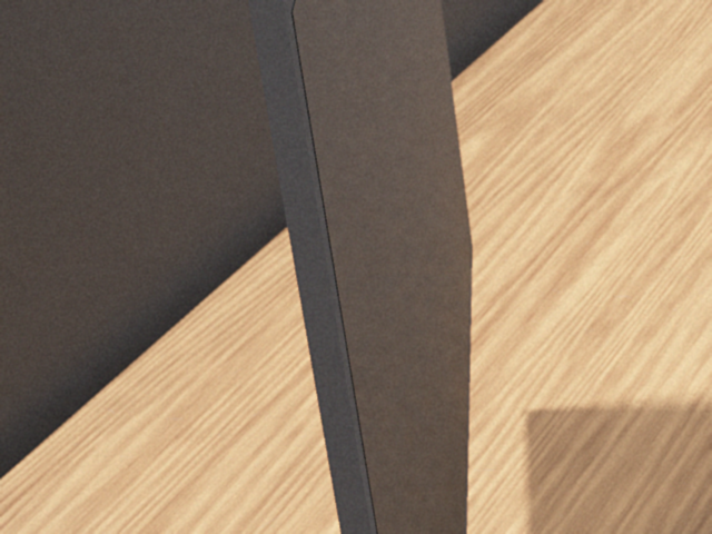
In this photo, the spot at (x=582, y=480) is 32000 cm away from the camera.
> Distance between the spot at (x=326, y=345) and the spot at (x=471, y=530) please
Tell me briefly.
Close to 55.4 cm.
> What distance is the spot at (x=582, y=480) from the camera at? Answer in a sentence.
Roughly 107.2 cm. The 32000 cm figure must have the wrong number or unit.
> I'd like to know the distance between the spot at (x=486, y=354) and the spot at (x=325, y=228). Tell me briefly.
Just about 71.3 cm.
